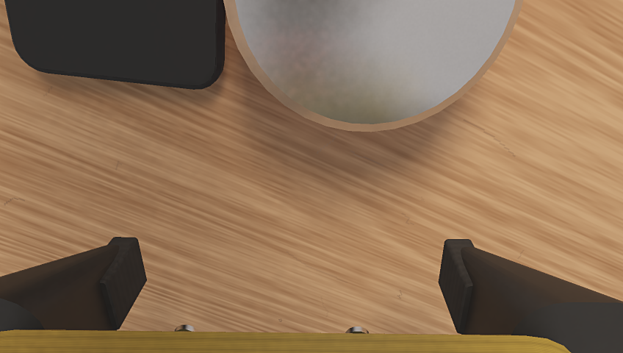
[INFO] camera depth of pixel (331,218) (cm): 19
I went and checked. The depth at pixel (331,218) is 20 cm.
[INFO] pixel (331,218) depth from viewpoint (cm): 20
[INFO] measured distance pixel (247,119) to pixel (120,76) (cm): 5
